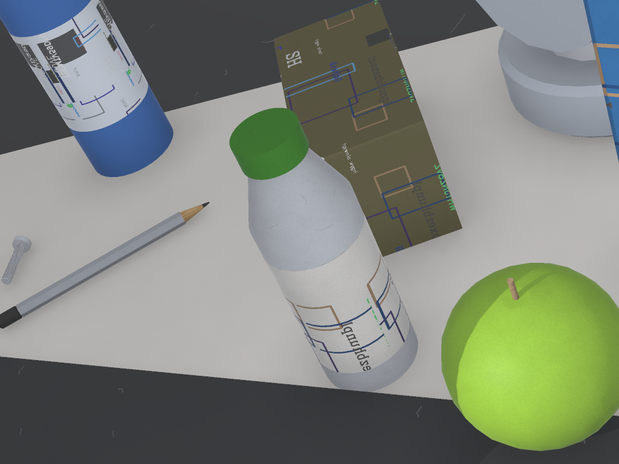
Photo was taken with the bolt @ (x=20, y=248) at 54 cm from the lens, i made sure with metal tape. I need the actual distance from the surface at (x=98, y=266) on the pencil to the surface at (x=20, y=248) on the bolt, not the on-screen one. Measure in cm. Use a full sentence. Between the surface at (x=98, y=266) on the pencil and the surface at (x=20, y=248) on the bolt, the distance is 5.6 cm.
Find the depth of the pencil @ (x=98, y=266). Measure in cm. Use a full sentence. Relative to the camera, the pencil @ (x=98, y=266) sits at a depth of 50.8 cm.
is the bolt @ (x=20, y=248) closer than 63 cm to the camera Yes.
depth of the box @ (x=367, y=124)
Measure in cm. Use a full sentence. The range from the camera to the box @ (x=367, y=124) is 42.2 cm.
